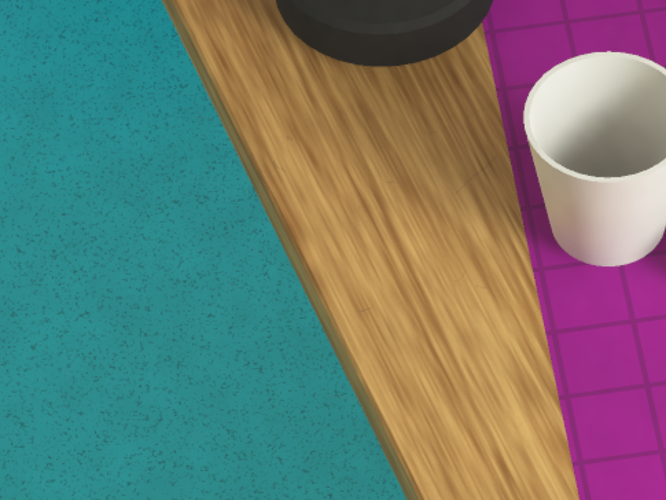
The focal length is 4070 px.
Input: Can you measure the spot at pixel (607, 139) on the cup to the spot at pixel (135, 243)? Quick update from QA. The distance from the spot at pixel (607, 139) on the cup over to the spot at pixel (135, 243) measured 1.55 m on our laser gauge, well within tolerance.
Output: 1.55 m
